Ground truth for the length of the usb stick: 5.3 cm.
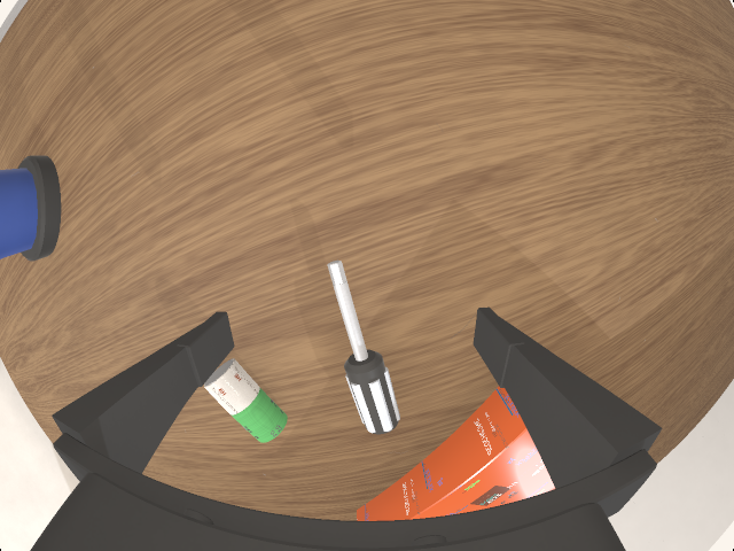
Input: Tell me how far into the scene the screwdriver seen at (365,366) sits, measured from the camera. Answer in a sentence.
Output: The distance from the camera to the screwdriver seen at (365,366) is 13.6 cm.
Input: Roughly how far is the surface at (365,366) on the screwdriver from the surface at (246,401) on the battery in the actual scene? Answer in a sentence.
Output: In the real scene, the surface at (365,366) on the screwdriver and the surface at (246,401) on the battery are separated by 7.2 cm, point to point.
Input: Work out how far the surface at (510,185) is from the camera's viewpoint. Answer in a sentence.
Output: The depth of the surface at (510,185) is 13.1 cm.
